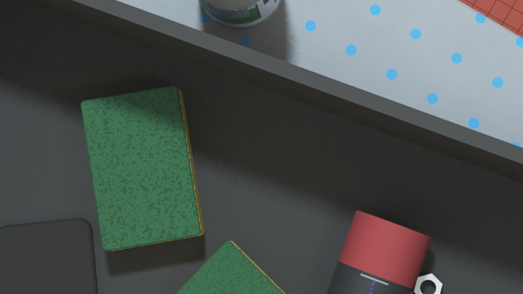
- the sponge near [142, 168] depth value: 116.8 cm.
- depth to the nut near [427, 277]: 118.2 cm.
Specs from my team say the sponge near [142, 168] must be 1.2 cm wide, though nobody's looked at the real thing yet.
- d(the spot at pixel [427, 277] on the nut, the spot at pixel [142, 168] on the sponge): 23.1 cm.
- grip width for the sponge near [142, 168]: 7.6 cm.
